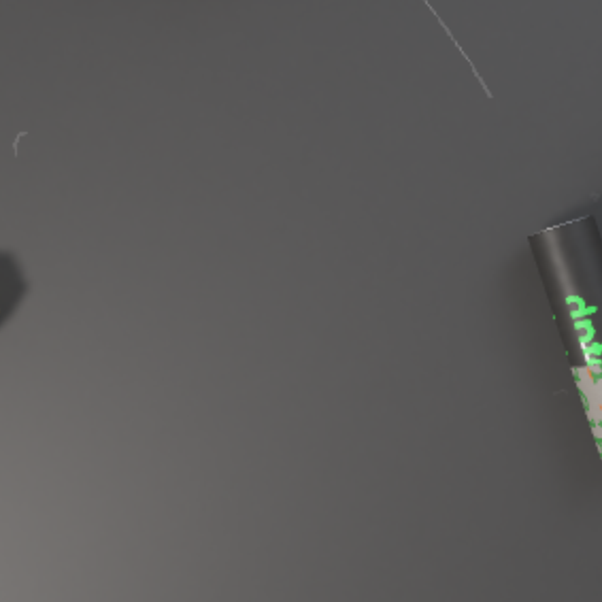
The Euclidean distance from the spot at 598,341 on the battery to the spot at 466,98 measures 61 mm.
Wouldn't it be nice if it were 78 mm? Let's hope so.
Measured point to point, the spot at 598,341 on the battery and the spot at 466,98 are 61 mm apart.
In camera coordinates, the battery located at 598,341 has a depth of 172 mm.
